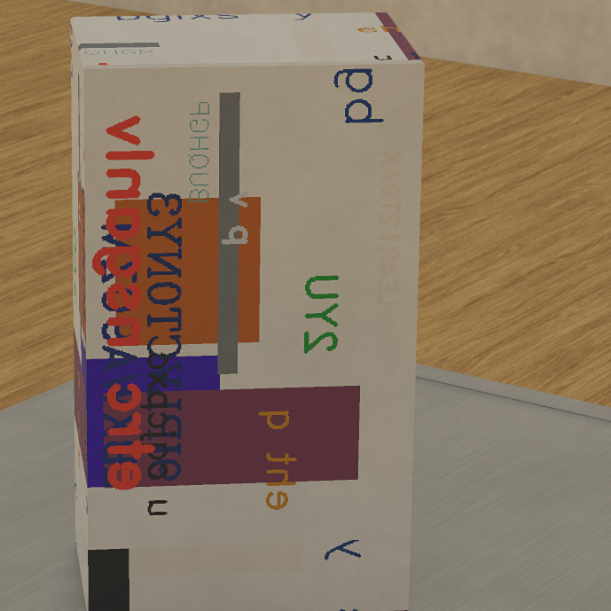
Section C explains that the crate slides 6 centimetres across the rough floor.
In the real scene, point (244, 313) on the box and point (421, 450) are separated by 18 centimetres, point to point.
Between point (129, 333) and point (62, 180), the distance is 285 centimetres.
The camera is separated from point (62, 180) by 364 centimetres.
